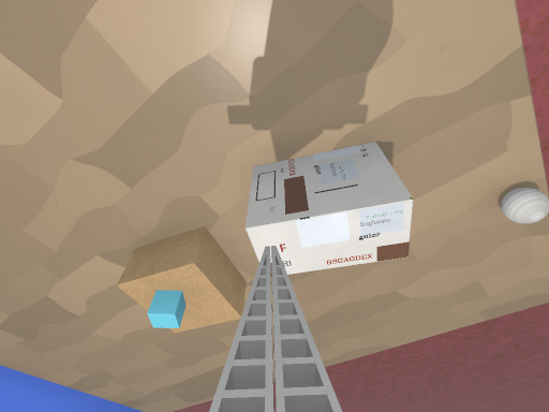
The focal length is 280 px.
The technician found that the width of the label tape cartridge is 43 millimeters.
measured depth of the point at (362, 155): 265 millimeters
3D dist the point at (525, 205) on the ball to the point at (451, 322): 294 millimeters
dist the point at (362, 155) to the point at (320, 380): 218 millimeters
